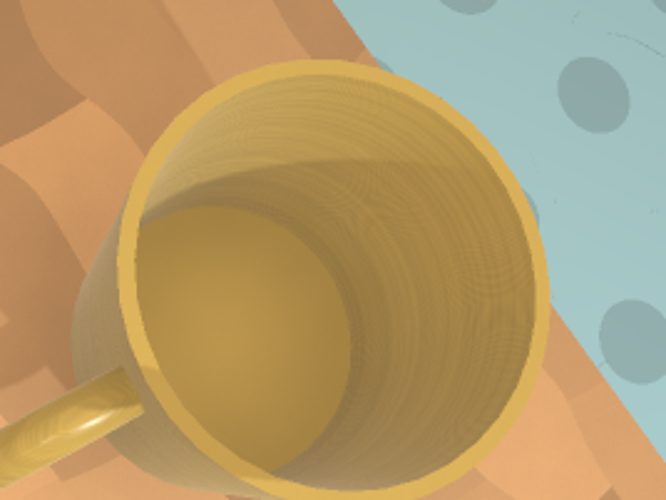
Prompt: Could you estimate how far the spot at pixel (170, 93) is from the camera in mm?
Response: roughly 250mm

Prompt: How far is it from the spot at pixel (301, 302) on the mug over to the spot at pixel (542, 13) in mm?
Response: roughly 133mm

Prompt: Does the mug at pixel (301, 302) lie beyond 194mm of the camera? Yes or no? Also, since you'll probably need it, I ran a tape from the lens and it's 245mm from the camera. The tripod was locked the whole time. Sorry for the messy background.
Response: yes

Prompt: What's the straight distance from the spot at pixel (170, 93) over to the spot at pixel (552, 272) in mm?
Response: roughly 129mm

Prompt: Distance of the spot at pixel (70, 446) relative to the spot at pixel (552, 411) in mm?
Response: roughly 168mm

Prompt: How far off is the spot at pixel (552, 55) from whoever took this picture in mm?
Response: roughly 302mm

